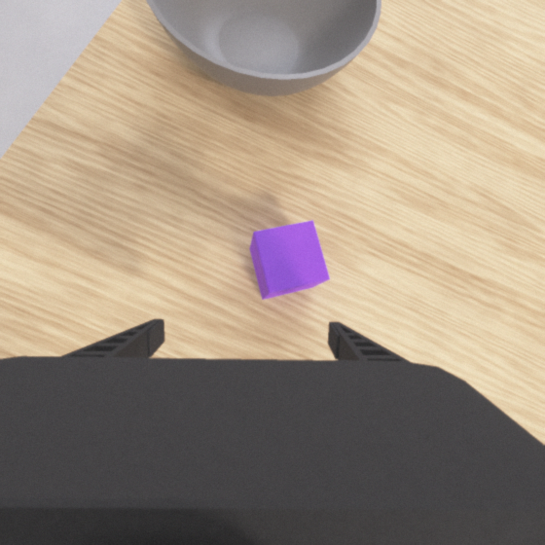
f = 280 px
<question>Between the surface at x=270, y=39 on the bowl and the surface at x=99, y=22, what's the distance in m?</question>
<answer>1.155</answer>
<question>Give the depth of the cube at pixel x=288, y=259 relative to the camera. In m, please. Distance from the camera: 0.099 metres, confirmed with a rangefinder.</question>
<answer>0.099</answer>
